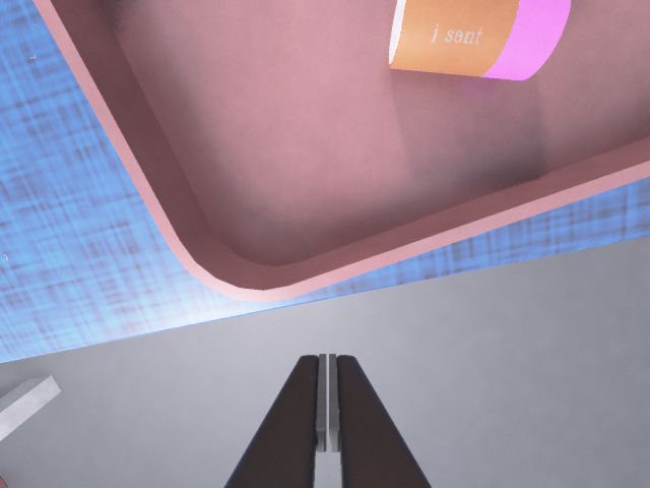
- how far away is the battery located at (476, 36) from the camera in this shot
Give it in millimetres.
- The distance from the camera to the battery located at (476, 36) is 108 millimetres.
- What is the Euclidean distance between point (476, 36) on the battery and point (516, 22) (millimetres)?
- Taking depth into account, point (476, 36) on the battery and point (516, 22) are 14 millimetres apart.
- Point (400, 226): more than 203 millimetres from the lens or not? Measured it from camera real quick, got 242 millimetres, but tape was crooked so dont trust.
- no
